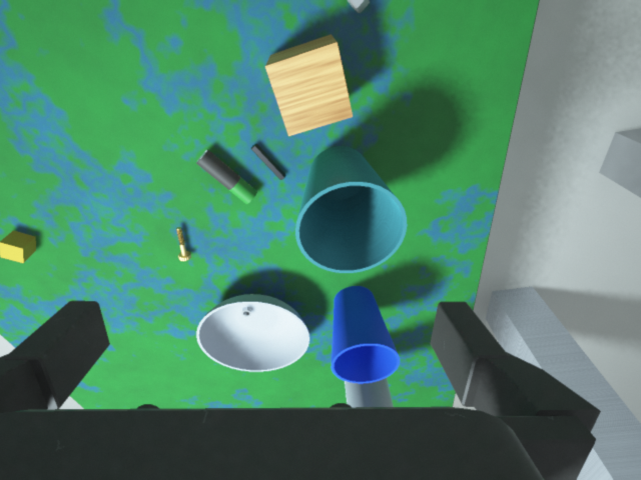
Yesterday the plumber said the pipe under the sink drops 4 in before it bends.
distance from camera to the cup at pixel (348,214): 14 in
